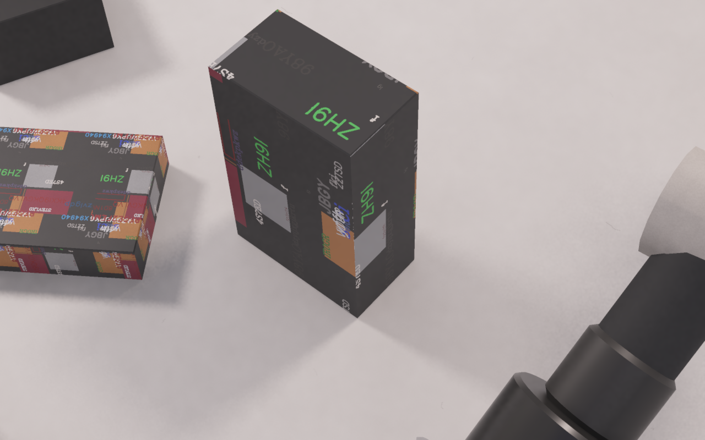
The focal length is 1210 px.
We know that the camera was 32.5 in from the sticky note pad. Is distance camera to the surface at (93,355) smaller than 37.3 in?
Yes.
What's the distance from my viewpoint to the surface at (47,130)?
The surface at (47,130) is at a depth of 32.9 in.
